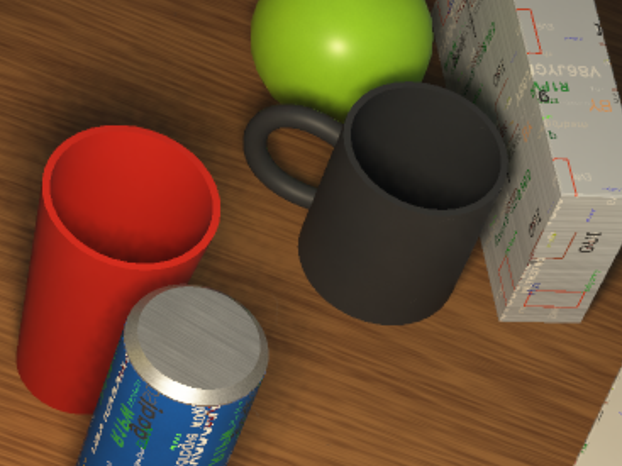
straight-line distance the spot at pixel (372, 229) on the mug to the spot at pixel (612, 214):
0.1 m
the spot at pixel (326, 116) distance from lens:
1.39 m
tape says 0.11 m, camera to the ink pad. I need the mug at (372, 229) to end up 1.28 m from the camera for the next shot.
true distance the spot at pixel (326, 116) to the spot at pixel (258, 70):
0.07 m
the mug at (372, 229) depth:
1.38 m
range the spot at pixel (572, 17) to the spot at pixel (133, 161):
0.22 m
